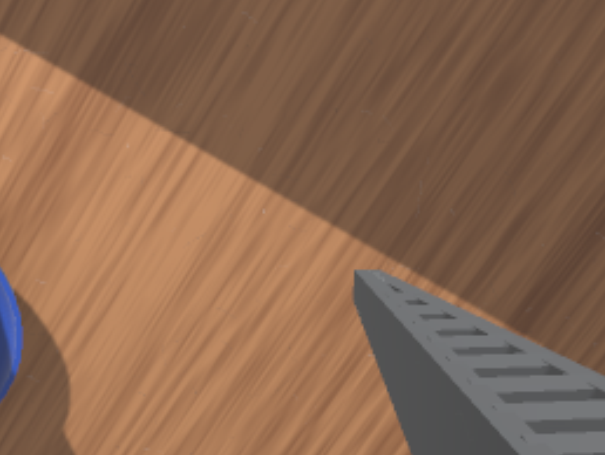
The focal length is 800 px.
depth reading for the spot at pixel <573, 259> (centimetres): 47.7
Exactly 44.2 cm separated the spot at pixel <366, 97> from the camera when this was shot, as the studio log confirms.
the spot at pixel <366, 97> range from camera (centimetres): 44.2
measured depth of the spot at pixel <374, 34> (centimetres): 43.1
